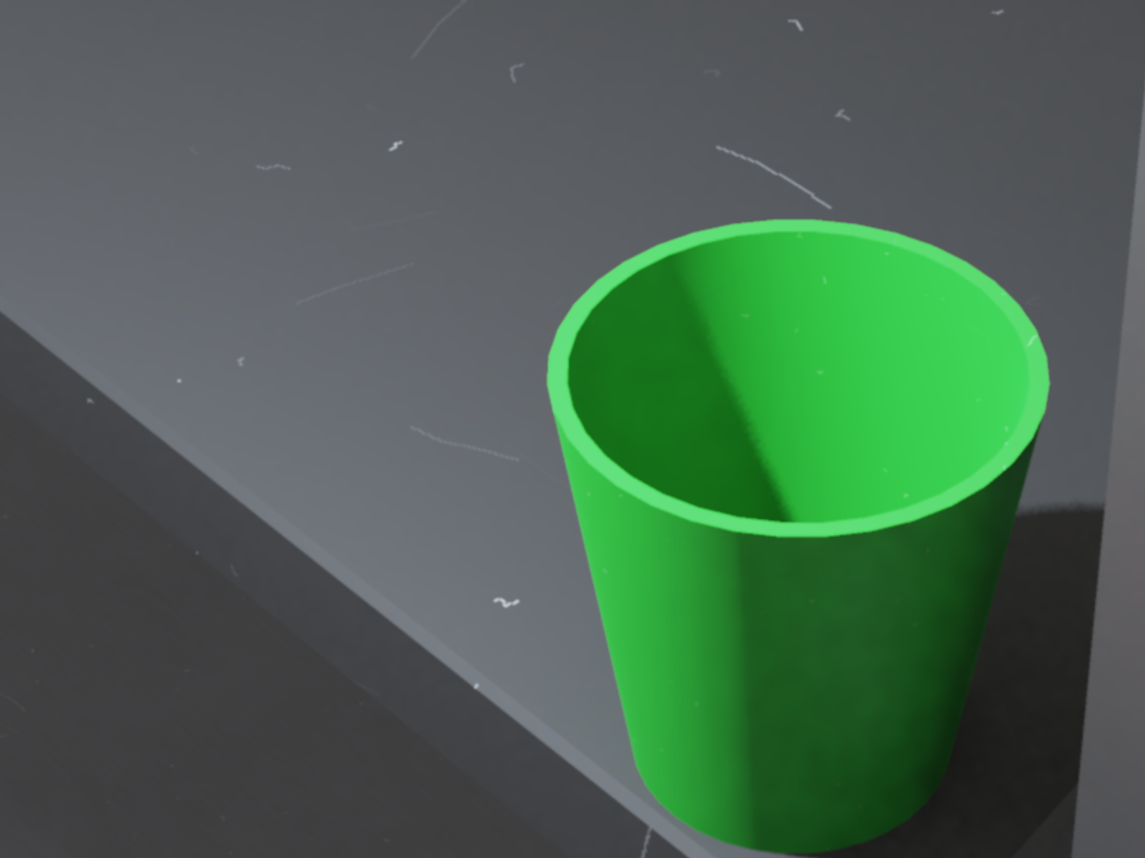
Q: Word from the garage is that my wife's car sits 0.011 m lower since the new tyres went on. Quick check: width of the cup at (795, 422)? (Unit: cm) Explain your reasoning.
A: Distance from the camera: about 55.8 cm
Opposite edges: (593, 581), (1024, 481)
Span in the image = sqrt((1024 - 593)^2 + (581 - 481)^2) = 442 px
Focal length: about 3480 px
Real span = distance from the camera * span in the image / focal length = 55.8 * 442 / 3480 = 7.1 cm
